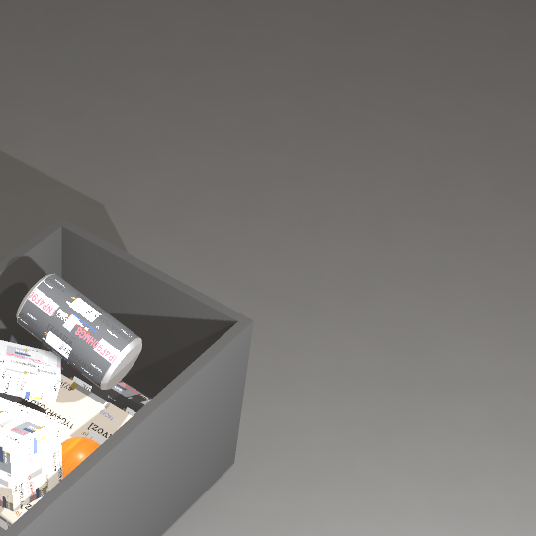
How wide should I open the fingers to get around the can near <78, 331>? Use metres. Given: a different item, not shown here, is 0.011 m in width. 0.06 m
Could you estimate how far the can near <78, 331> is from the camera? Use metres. 1.42 m
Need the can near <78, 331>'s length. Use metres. 0.13 m
